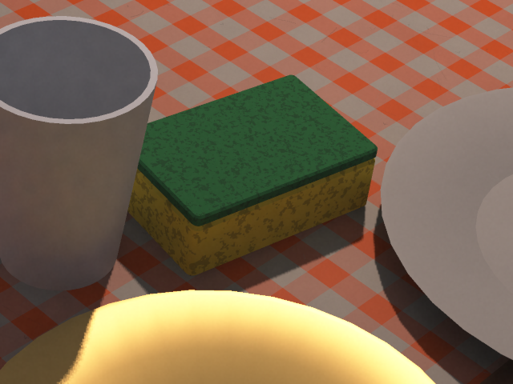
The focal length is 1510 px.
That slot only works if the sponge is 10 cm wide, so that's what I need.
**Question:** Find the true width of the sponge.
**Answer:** 7 cm

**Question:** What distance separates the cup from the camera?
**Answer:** 60 cm

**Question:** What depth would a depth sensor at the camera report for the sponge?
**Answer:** 67 cm

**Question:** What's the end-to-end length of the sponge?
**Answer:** 11 cm

